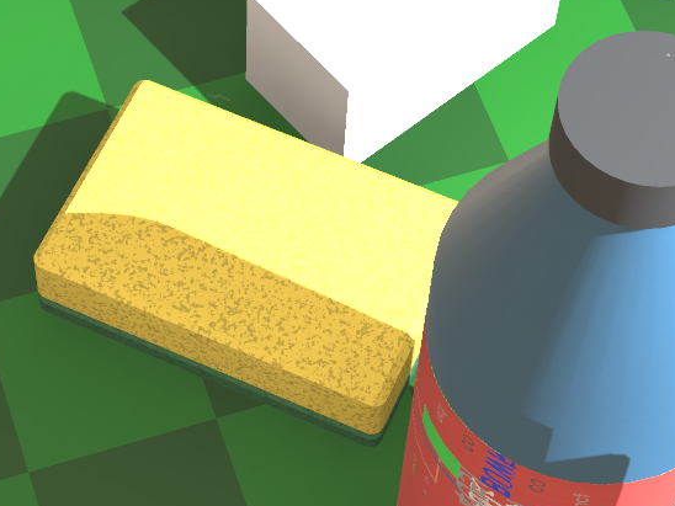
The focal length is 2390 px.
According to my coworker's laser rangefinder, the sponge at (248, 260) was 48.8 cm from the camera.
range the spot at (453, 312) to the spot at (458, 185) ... 15.5 cm
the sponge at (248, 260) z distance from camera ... 48.8 cm
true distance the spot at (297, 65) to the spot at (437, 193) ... 4.1 cm
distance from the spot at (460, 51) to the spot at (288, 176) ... 5.1 cm
